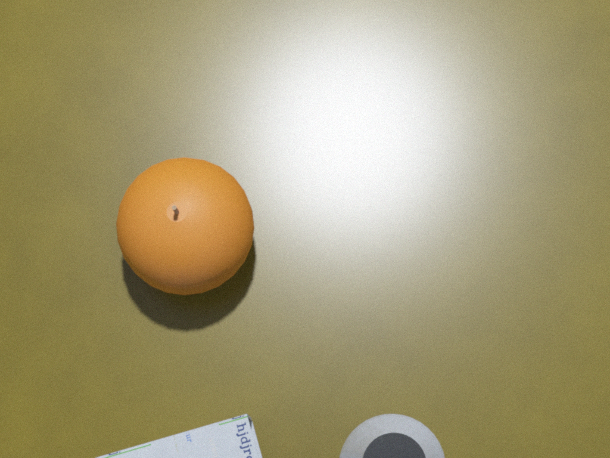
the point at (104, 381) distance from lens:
73.1 cm
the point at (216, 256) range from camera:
68.5 cm
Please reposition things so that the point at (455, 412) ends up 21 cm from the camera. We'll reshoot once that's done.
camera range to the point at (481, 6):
77 cm
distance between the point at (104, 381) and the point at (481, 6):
31.3 cm
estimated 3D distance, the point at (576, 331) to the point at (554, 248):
4.9 cm
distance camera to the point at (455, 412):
72 cm
